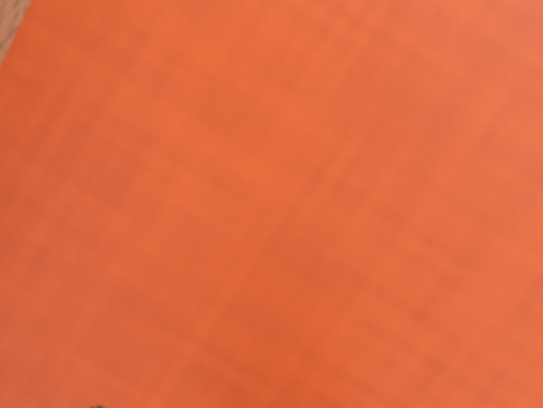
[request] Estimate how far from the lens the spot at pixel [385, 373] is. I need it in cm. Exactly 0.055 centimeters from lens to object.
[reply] Roughly 8.9 centimeters. The 0.055 centimeters figure must have the wrong number or unit.
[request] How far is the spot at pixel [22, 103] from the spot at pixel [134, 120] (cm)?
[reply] The distance is about 1.1 centimeters.
